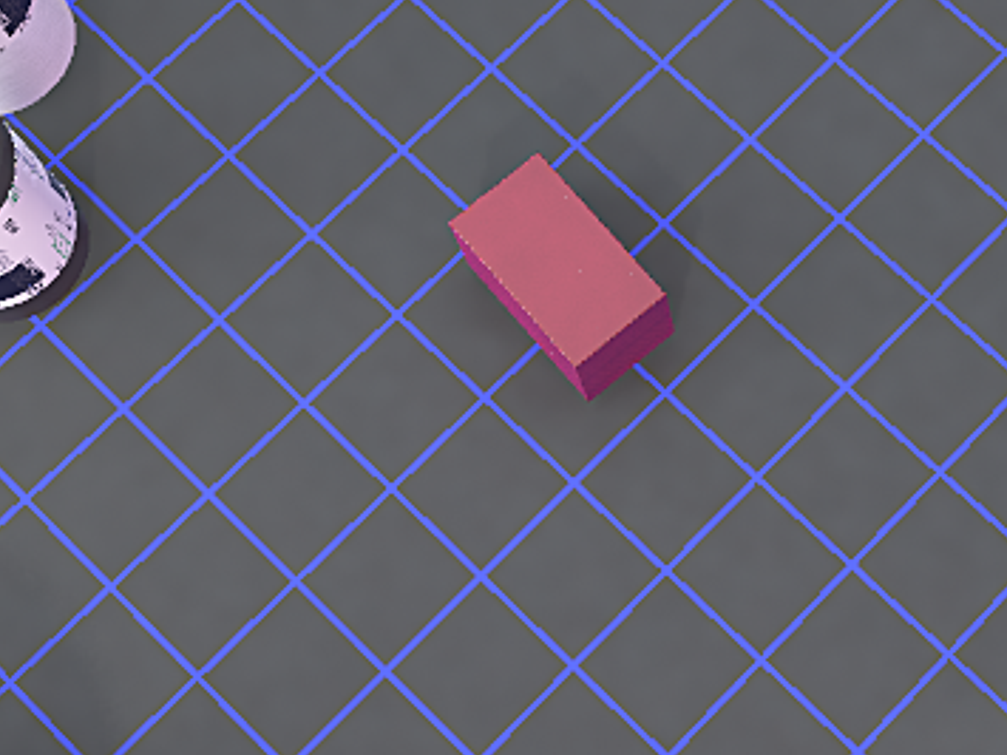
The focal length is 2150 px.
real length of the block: 7.7 cm.
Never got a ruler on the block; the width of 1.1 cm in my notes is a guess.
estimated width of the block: 4.4 cm.
